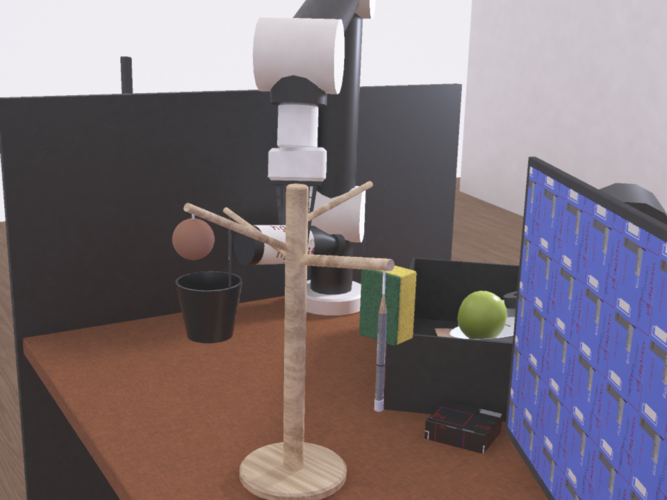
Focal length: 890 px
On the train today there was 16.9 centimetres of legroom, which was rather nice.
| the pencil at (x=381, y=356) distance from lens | 97.6 centimetres. |
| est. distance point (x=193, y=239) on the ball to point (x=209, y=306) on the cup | 25 centimetres. |
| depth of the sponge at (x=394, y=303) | 111.6 centimetres. |
